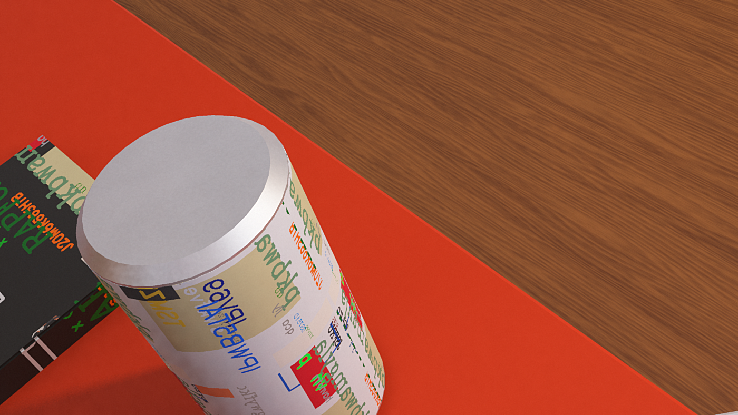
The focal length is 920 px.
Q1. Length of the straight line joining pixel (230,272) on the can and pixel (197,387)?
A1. 0.06 meters

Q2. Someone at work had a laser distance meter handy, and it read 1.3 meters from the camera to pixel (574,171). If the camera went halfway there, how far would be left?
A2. 0.65 meters

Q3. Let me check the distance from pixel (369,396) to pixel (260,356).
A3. 0.069 meters

